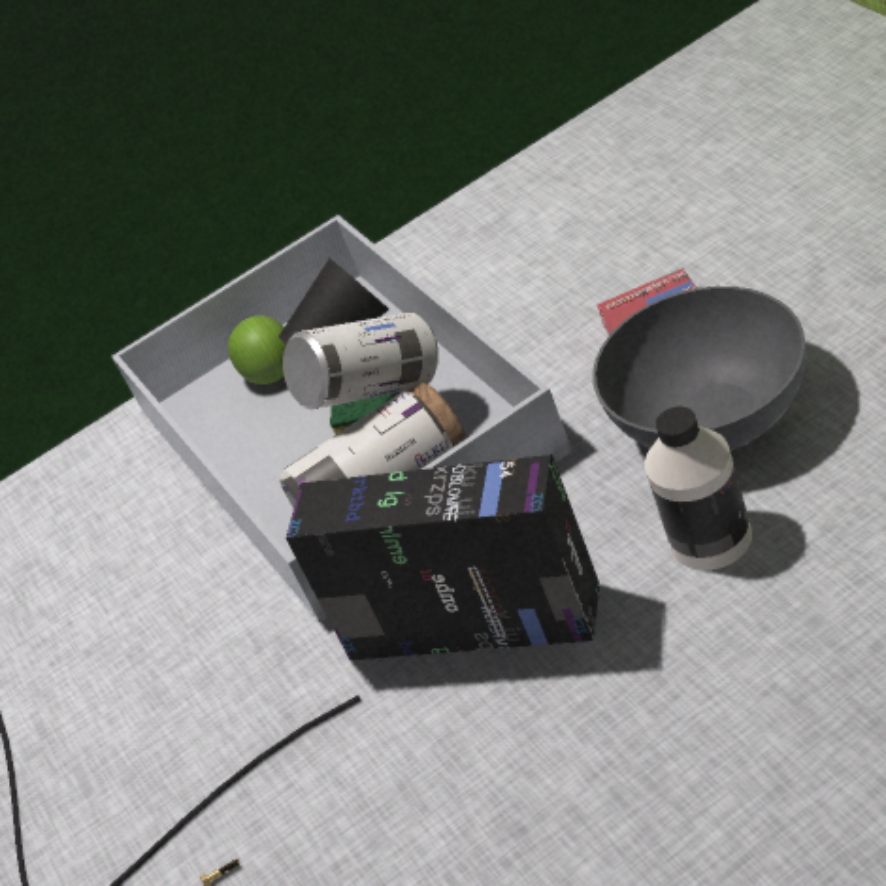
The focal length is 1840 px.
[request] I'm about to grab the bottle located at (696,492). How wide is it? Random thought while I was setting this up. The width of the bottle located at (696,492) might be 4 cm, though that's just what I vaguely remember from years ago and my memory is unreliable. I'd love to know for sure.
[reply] About 6 cm
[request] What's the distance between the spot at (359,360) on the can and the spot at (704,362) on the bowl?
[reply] About 30 cm
